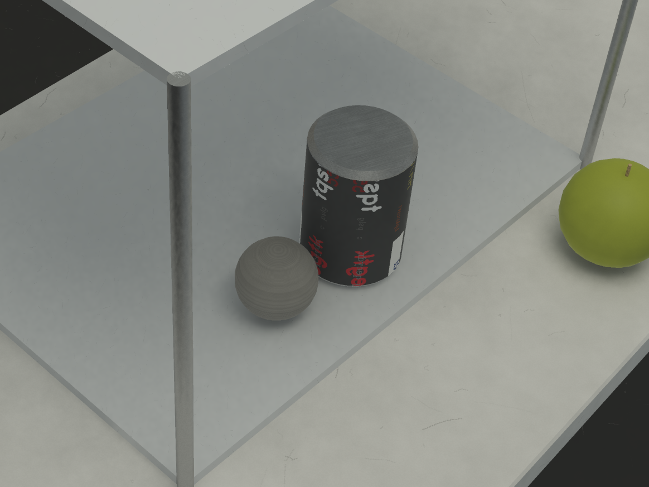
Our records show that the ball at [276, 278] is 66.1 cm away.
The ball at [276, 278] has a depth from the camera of 66.1 cm.
